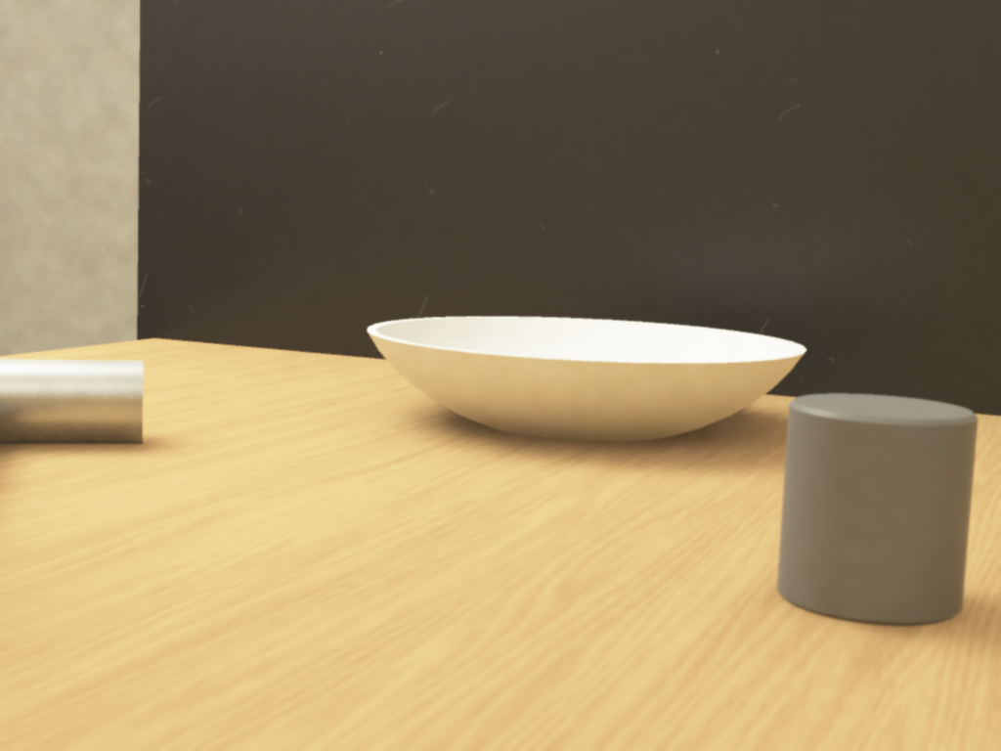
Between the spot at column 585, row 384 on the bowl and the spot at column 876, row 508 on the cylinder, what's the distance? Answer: 18.2 centimeters
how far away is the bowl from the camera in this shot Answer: 45.9 centimeters
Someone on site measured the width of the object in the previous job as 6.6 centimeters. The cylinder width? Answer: 3.8 centimeters
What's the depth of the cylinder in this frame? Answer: 28.6 centimeters
